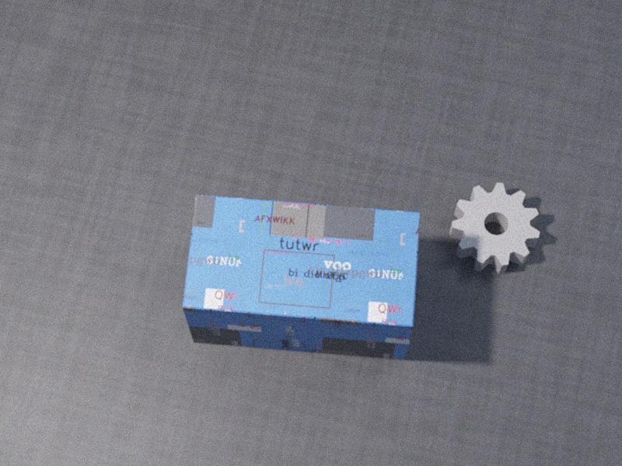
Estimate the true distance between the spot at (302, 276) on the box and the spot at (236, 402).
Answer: roughly 4.1 in
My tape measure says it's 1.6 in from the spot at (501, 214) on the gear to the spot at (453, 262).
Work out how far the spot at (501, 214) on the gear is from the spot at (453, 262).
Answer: 1.6 in
